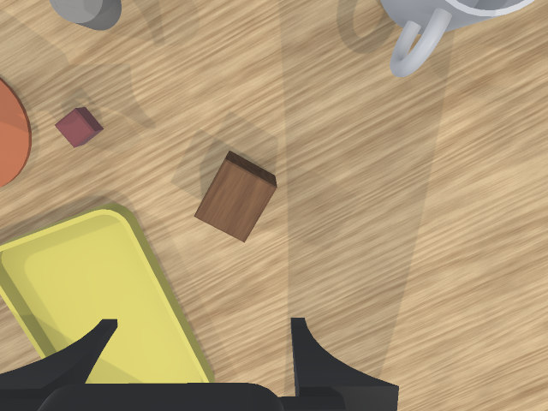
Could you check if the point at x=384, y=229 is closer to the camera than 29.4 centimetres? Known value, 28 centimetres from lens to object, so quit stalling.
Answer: yes
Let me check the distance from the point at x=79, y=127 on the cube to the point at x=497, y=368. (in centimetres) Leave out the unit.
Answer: 35.1
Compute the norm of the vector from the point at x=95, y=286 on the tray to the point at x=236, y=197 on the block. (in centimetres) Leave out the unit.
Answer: 13
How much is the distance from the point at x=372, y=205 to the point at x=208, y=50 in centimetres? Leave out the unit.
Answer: 14.6
